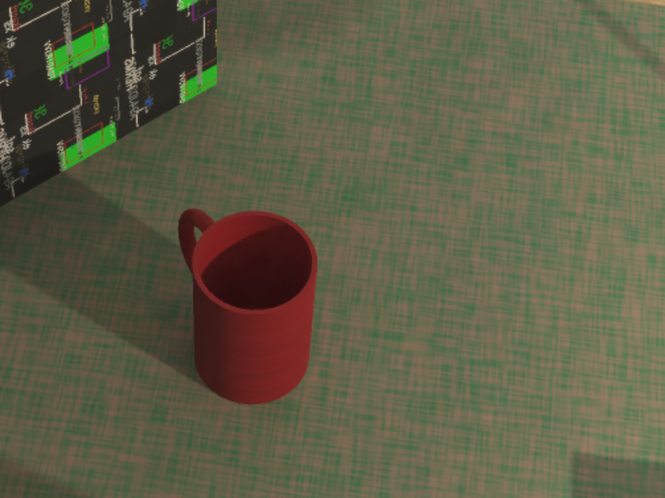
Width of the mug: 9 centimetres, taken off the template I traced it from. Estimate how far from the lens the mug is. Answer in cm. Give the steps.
Real span ≈ 9.0 cm (your figure)
Opposite edges: (193, 306), (312, 306)
Span in pixels = 312 - 193 = 119 px
Focal length ≈ 1640 px
Distance from the camera = focal length × real span / span in pixels = 1640 × 9.0 / 119 = 124.0 cm
